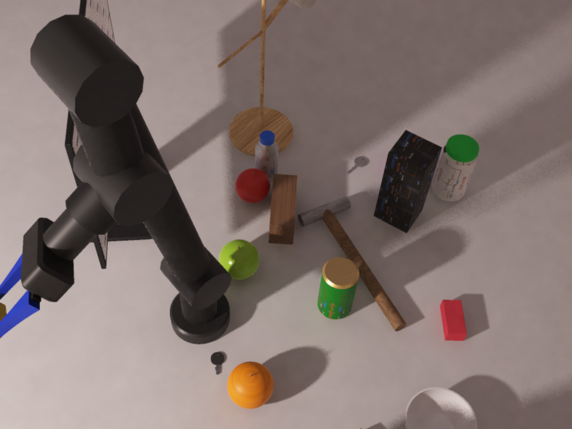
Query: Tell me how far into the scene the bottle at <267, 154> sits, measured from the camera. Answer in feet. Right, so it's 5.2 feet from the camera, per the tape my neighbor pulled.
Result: 5.2 feet.
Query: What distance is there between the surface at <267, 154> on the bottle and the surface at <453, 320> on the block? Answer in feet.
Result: 1.7 feet.
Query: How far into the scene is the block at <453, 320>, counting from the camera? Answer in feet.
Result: 4.7 feet.
